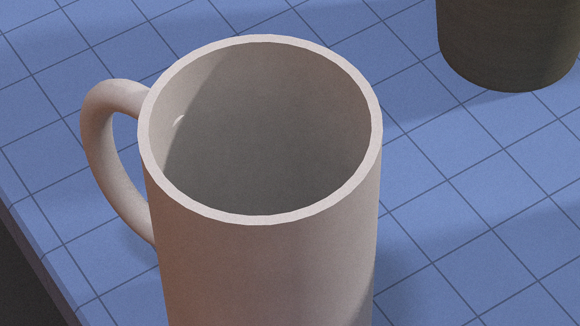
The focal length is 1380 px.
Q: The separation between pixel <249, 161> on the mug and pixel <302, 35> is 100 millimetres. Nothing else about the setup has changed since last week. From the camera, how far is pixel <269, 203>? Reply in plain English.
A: Depth: 364 millimetres.
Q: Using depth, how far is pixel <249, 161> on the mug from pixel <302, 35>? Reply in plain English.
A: 100 millimetres
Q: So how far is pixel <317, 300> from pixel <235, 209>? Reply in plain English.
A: It comes to 58 millimetres.
